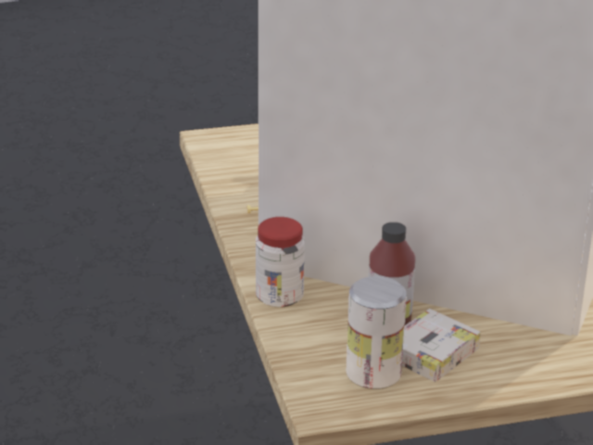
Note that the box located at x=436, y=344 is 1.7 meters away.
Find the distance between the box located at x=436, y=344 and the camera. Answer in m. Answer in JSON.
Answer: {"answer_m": 1.7}
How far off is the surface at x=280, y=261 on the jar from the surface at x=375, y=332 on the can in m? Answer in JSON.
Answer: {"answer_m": 0.2}
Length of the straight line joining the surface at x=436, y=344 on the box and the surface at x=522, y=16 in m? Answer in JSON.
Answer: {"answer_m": 0.41}
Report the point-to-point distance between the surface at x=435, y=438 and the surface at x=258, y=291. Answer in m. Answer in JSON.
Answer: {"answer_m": 0.98}
